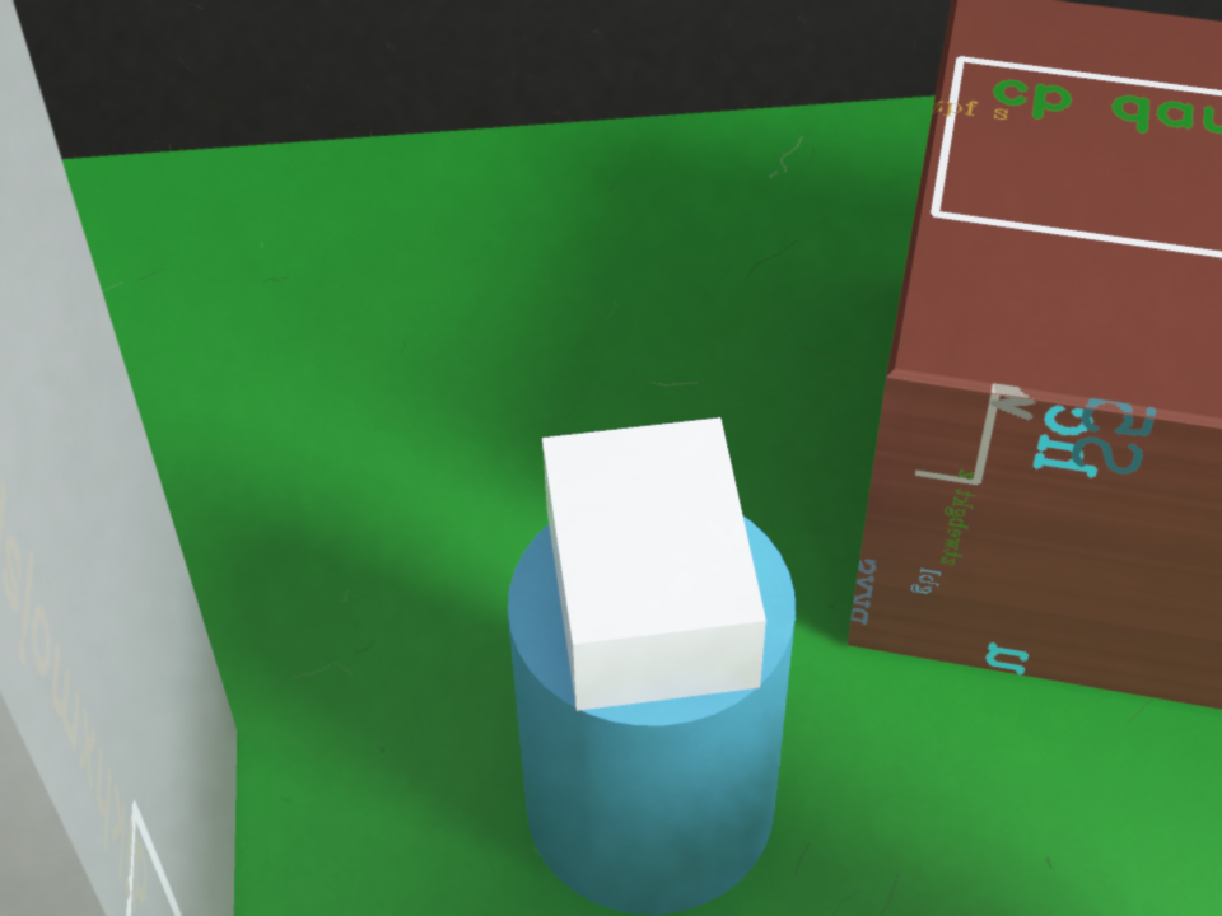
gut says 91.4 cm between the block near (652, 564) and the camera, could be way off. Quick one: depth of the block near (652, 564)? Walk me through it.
True size ≈ 2.9 cm
Edges: (636, 428), (675, 697)
Size in pixels = √((675 - 636)² + (697 - 428)²) = 272 px
Focal length ≈ 1990 px
Depth = focal length · true size / size in pixels = 1990 · 2.9 / 272 = 21.2 cm
